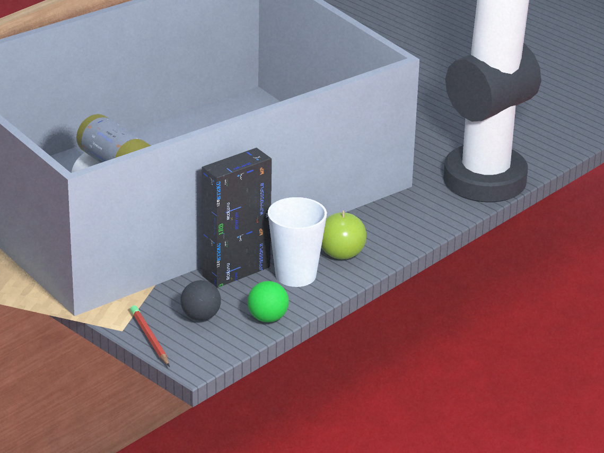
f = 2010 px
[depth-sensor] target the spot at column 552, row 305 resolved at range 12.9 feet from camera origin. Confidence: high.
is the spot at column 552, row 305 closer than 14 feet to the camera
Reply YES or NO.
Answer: YES
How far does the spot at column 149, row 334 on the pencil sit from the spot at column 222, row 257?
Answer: Approximately 0.5 feet
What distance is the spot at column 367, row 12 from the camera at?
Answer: Approximately 10.5 feet
